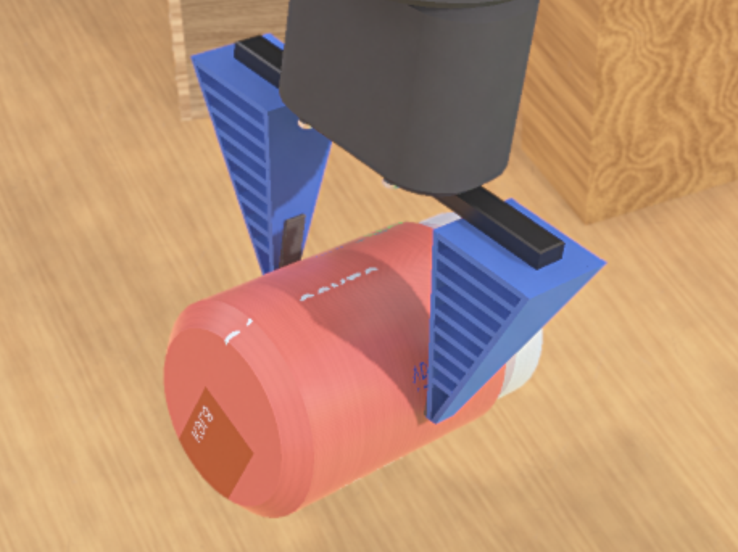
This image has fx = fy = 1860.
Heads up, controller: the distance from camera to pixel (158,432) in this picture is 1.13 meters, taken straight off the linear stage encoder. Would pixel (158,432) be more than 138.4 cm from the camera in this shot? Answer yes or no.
no

